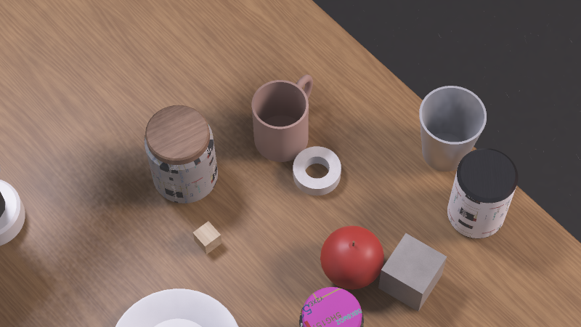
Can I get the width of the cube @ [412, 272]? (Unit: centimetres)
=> 6cm.
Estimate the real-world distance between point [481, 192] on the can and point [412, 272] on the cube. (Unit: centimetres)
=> 13cm.
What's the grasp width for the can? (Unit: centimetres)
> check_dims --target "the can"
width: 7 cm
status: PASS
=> 7cm.
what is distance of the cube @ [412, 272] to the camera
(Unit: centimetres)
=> 138cm.
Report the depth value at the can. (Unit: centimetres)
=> 137cm.
